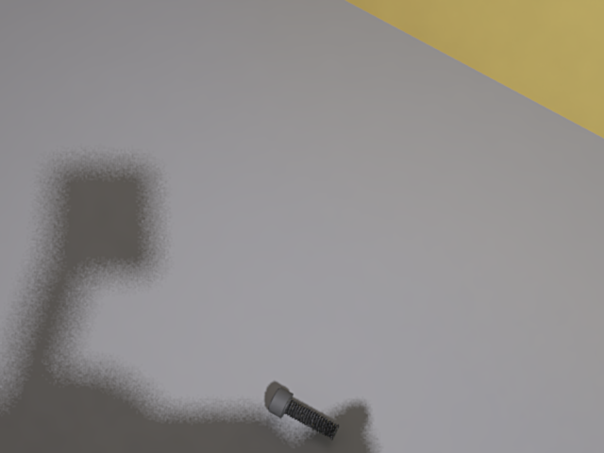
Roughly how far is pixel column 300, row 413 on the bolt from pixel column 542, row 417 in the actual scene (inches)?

3.5 inches

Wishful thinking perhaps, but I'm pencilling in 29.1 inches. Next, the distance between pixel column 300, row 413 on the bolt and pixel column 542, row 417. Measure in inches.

3.5 inches

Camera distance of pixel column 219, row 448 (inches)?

7.7 inches

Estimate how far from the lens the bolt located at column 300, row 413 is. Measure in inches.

7.8 inches

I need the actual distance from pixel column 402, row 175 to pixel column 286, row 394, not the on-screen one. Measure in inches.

5.2 inches

